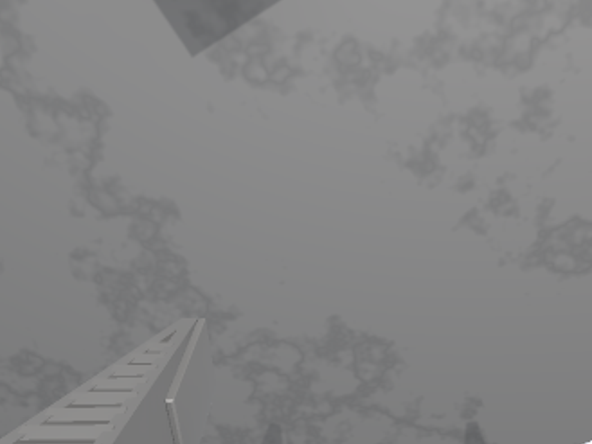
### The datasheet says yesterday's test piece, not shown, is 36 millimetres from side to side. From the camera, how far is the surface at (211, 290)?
235 millimetres

